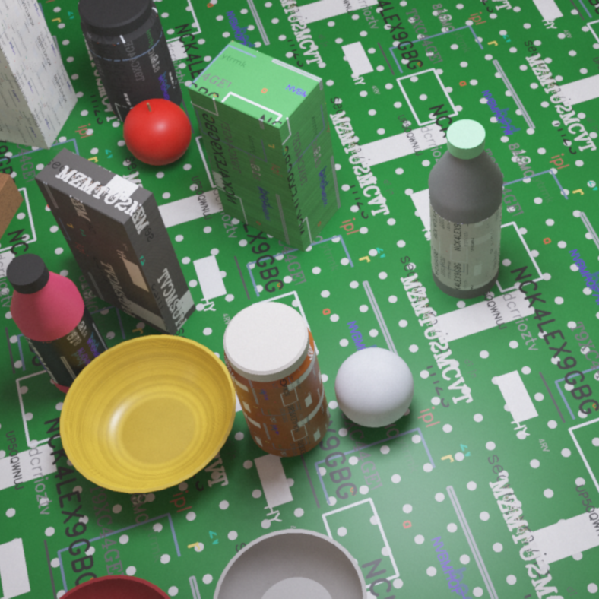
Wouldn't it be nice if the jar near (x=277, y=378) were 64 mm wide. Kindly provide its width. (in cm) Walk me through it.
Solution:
Depth ≈ 84.6 cm
Edge pixels: (237, 393), (319, 365)
Span in pixels = √((319 − 237)² + (393 − 365)²) = 87 px
Focal length ≈ 1100 px
Physical span = depth × span in pixels / focal length = 84.6 × 87 / 1100 = 6.7 cm
